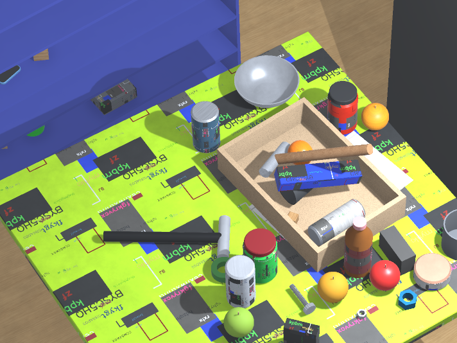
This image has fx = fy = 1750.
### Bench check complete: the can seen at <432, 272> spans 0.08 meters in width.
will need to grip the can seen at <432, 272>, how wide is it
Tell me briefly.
In reality, the can seen at <432, 272> is 0.08 meters wide.

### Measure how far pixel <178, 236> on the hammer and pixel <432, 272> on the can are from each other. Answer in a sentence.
In the real scene, pixel <178, 236> on the hammer and pixel <432, 272> on the can are separated by 0.56 meters, point to point.

